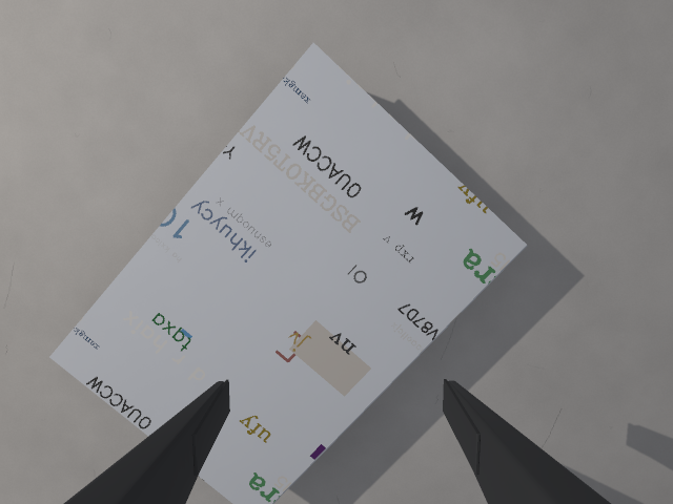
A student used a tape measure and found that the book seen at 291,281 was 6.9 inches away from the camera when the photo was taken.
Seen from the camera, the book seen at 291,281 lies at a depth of 6.9 inches.
